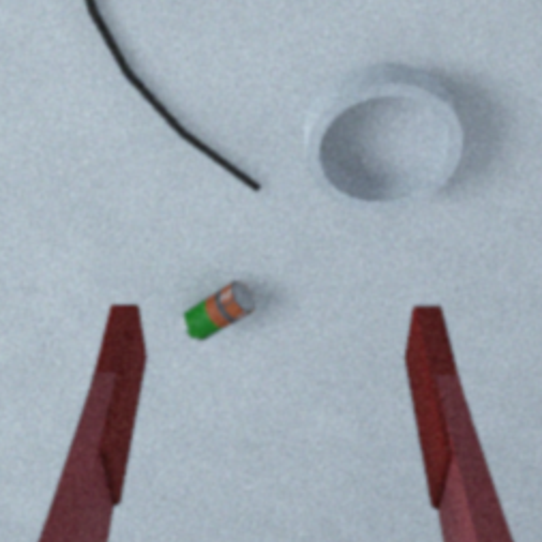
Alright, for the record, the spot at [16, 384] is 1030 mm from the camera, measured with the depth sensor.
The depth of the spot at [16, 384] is 1030 mm.
